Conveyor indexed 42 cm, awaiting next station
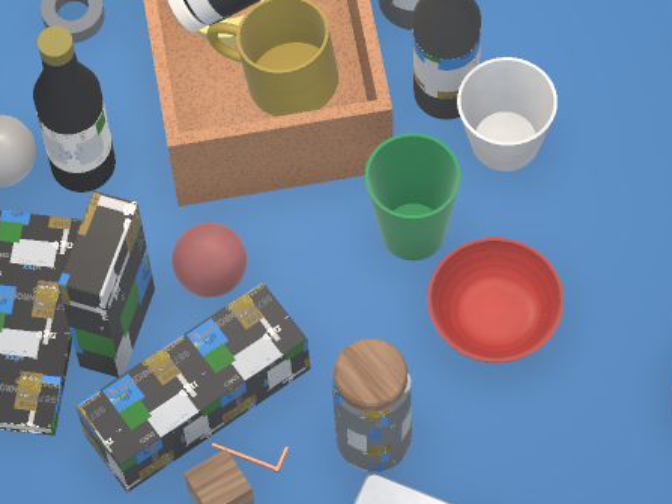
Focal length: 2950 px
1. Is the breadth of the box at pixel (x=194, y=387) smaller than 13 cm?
yep
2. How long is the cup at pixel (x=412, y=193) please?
Approximately 12 cm.
